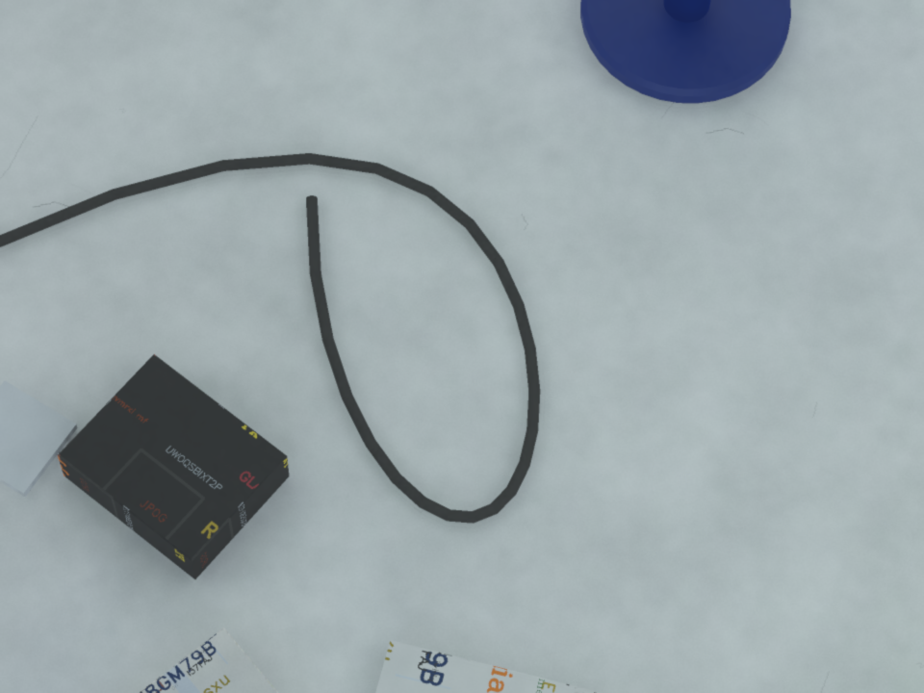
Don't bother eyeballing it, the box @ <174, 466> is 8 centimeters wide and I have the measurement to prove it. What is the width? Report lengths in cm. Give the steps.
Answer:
Real size = 8.0 cm (your figure)
So the width is 8.0 cm.
